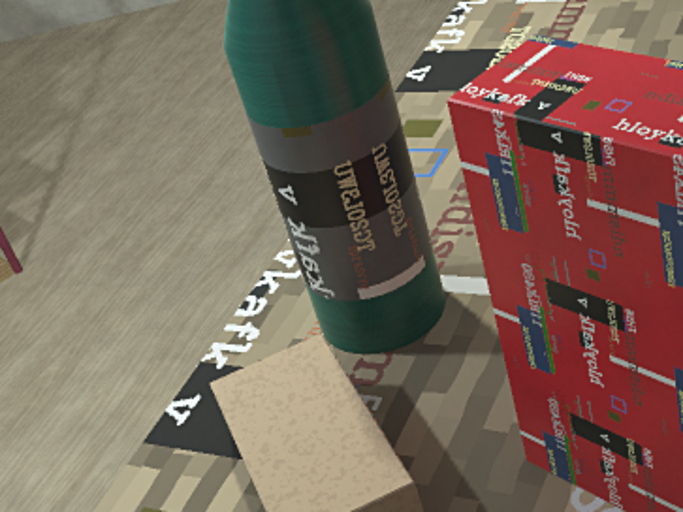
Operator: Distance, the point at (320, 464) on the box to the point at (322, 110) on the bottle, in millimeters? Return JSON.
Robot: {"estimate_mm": 168}
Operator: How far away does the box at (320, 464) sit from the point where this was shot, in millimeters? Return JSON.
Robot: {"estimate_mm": 518}
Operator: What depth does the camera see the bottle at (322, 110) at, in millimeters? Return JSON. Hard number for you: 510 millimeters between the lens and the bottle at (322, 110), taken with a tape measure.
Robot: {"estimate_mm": 510}
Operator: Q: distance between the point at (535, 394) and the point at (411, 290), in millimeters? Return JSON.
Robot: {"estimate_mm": 125}
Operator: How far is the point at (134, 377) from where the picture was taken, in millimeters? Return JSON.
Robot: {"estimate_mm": 1606}
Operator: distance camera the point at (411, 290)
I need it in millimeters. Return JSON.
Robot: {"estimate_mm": 579}
